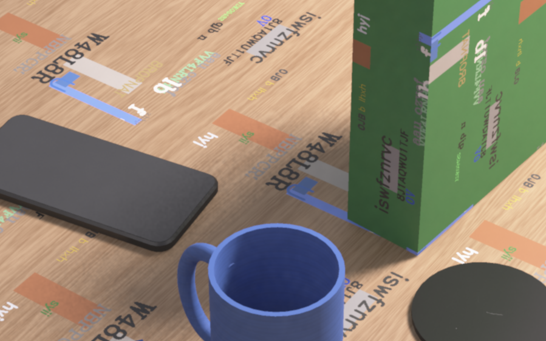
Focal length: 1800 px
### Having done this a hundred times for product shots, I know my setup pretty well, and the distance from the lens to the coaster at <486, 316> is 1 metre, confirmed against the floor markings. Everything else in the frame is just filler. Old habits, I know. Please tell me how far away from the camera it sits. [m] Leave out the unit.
1

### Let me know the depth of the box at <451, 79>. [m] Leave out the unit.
0.984

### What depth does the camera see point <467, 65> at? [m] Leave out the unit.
0.992

